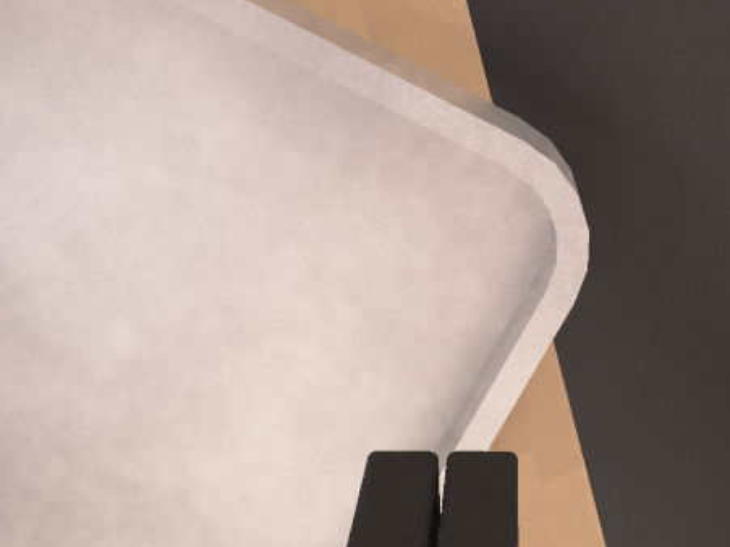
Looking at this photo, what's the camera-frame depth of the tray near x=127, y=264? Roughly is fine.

The depth is 27 cm.

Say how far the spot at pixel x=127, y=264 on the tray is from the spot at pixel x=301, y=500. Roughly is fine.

approx 8 cm

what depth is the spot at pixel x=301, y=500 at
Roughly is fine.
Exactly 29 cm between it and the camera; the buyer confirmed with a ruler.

It's 29 cm.

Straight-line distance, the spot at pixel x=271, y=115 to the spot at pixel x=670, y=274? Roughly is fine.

Straight line: 11 cm.

